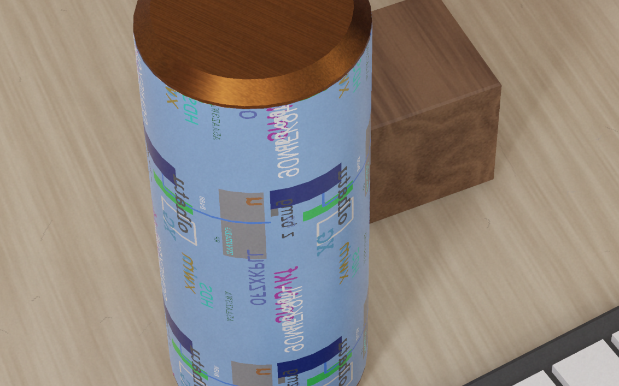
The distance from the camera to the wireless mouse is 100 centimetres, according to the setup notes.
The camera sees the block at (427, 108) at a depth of 55.3 centimetres.
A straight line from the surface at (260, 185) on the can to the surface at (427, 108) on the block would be 11.1 centimetres long.
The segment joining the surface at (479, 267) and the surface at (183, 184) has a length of 13.4 centimetres.
